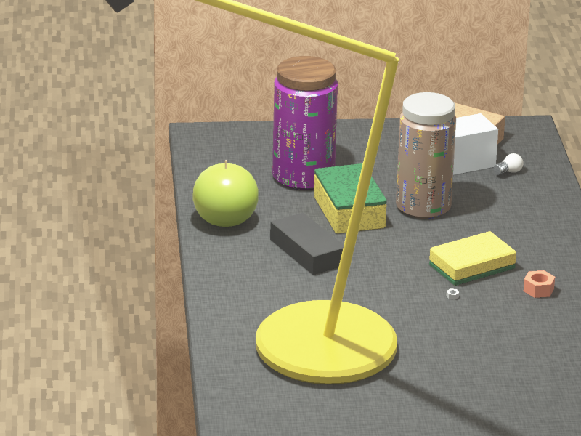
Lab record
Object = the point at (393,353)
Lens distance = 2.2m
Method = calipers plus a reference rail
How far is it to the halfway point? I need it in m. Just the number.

1.1

